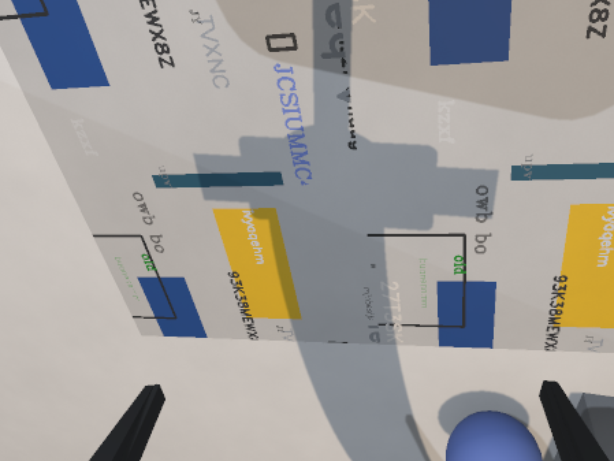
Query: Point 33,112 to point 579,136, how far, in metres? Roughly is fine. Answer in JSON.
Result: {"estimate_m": 0.26}
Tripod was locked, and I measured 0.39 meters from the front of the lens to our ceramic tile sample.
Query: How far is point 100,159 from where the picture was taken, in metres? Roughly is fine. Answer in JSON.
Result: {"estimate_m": 0.26}
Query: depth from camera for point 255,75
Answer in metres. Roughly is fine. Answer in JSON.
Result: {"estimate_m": 0.21}
